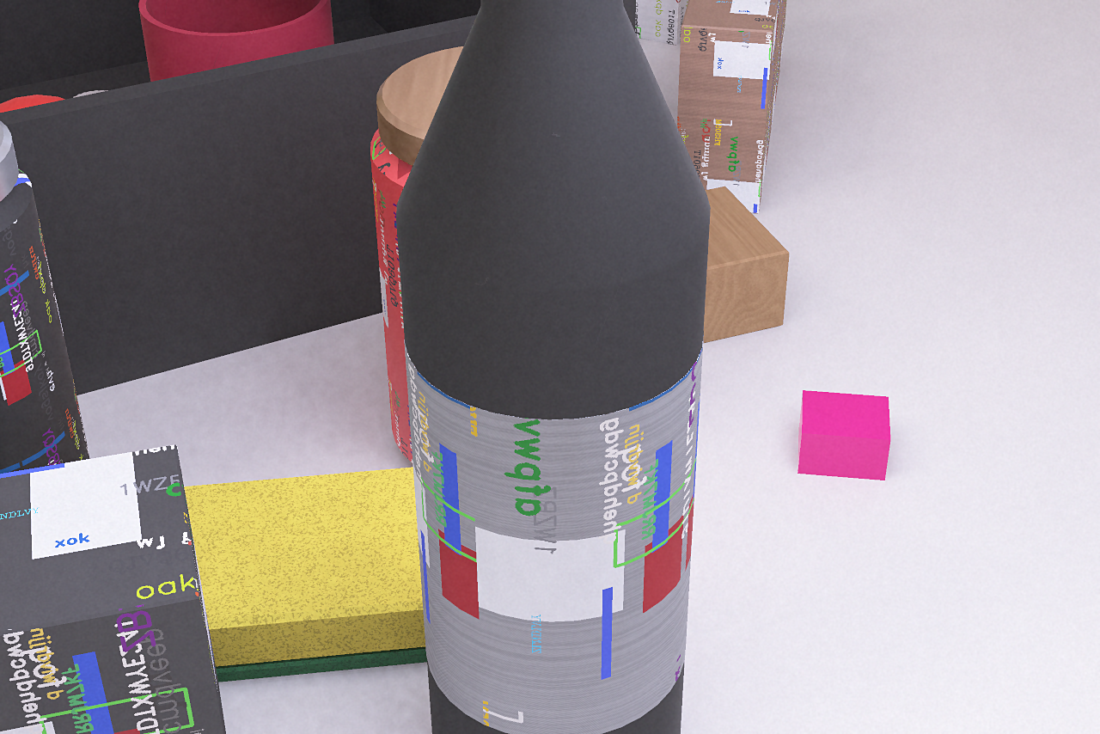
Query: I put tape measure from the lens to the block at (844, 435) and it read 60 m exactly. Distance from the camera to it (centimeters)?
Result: About 59.5 cm, going by the photo. Is 60 m a typo?
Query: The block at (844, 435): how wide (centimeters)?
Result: ~3.3 cm
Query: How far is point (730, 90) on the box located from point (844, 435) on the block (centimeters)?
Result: ~20.2 cm
